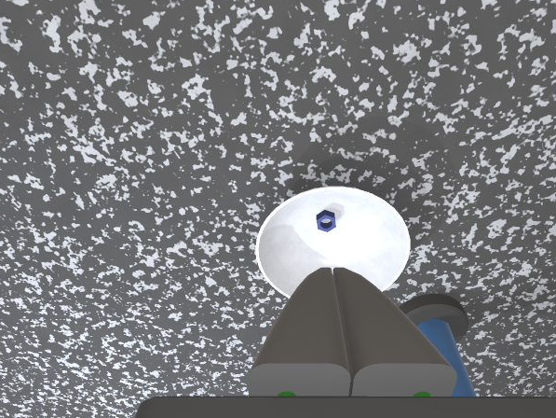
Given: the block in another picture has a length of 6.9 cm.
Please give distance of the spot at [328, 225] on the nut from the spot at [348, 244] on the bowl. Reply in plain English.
A string stretched from the spot at [328, 225] on the nut to the spot at [348, 244] on the bowl would measure 3.9 cm.
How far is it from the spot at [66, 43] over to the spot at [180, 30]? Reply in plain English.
The spot at [66, 43] and the spot at [180, 30] are 9.6 cm apart.
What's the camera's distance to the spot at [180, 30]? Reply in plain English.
Along the camera's viewing axis, the spot at [180, 30] is 32.5 cm out.
